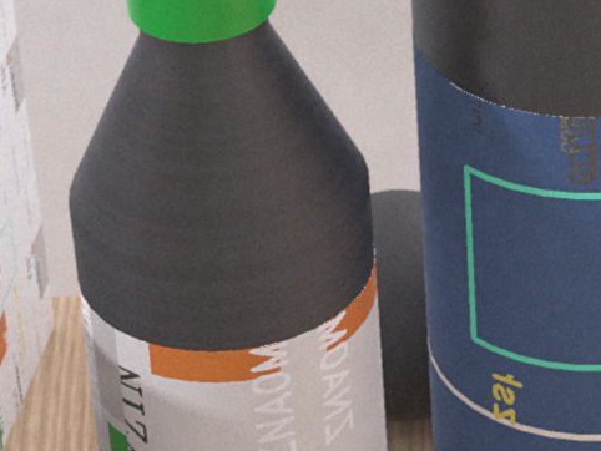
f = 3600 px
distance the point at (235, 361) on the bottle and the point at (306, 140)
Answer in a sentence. In the real scene, the point at (235, 361) on the bottle and the point at (306, 140) are separated by 1.9 in, point to point.
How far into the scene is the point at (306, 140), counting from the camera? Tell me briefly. The camera depth at the point at (306, 140) is 28.3 in.
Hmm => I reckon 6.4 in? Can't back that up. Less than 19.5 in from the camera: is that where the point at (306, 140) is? No.
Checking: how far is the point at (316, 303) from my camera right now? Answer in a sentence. The z-distance from the camera to the point at (316, 303) is 28.6 in.
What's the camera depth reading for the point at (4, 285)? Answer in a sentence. The range from the camera to the point at (4, 285) is 34.6 in.
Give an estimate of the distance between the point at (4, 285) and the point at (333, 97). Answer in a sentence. The Euclidean distance from the point at (4, 285) to the point at (333, 97) measures 11.4 in.
